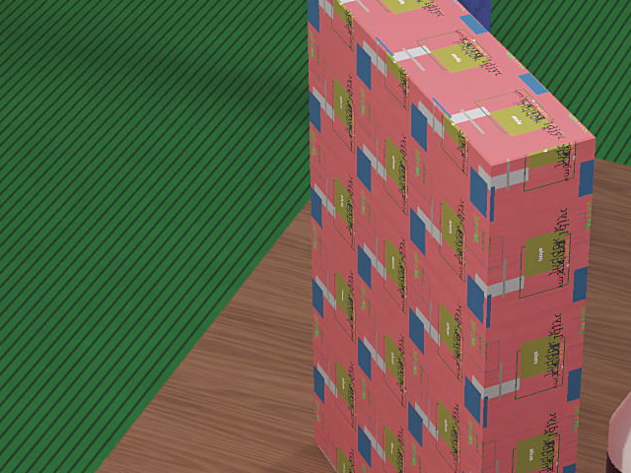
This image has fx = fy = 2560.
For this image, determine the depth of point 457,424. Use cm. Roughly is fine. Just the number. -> 120
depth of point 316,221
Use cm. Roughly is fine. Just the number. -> 131
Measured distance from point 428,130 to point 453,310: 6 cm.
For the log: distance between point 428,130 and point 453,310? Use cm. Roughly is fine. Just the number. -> 6
